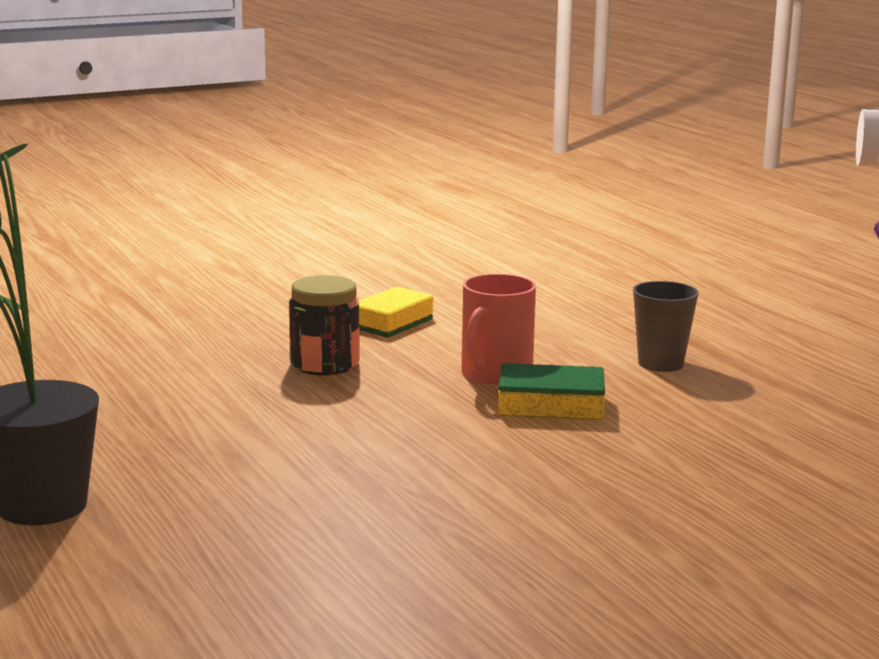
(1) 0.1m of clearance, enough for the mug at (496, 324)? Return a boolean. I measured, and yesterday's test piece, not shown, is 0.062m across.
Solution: True
